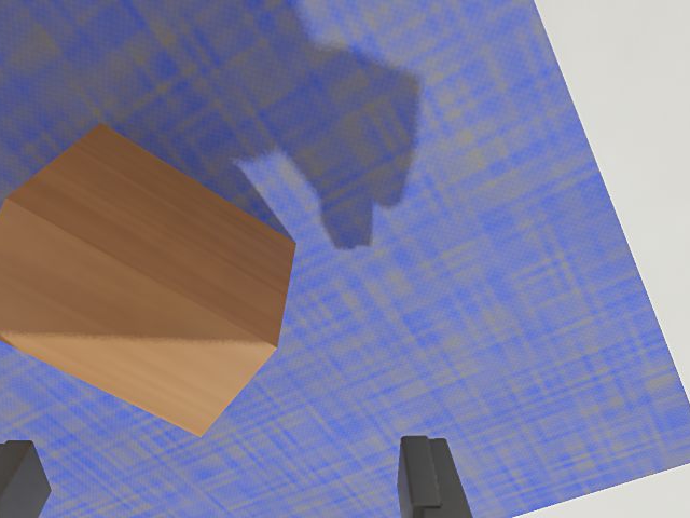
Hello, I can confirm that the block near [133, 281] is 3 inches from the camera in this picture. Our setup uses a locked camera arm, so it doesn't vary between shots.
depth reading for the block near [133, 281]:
3 inches.
